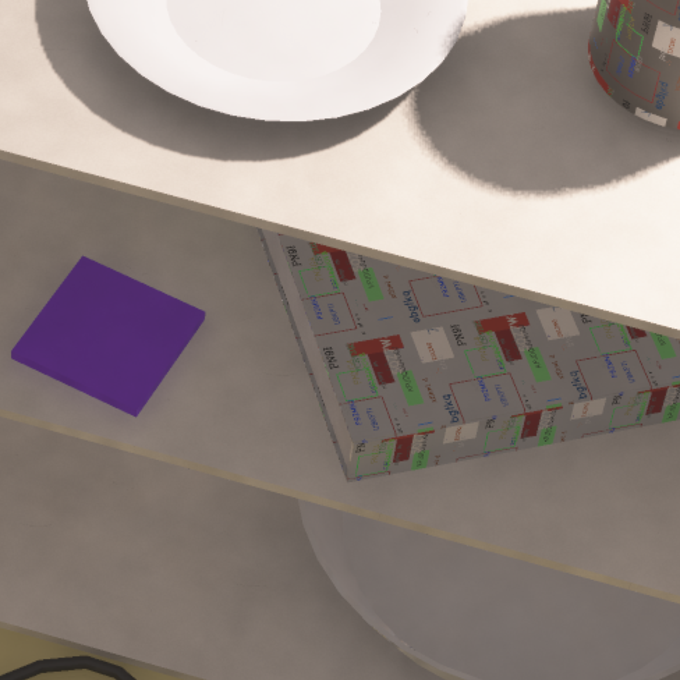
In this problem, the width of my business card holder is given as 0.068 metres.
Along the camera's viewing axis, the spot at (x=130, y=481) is 1.522 metres out.
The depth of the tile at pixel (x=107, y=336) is 1.351 metres.
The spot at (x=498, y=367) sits 1.332 metres from the camera.
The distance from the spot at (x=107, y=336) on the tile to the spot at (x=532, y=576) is 0.279 metres.
